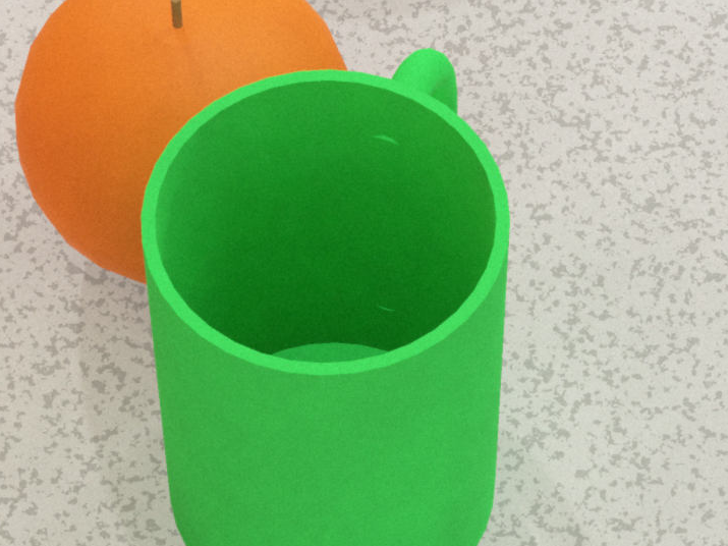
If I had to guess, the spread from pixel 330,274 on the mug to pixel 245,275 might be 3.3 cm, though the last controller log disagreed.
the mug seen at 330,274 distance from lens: 80.5 cm.
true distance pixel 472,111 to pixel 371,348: 8.1 cm.
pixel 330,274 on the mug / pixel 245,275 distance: 2.3 cm.
